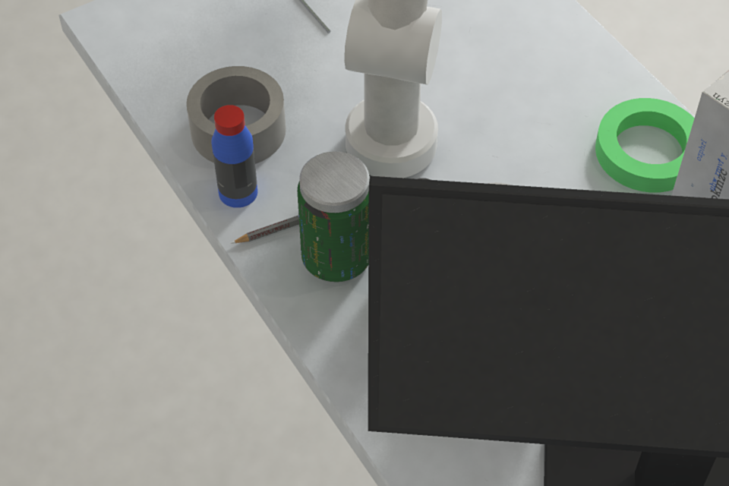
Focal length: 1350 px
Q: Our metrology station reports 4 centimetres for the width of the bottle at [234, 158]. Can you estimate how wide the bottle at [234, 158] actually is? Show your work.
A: Real size ≈ 4.0 cm (your figure)
There's nothing to calculate: the width is 4.0 cm.
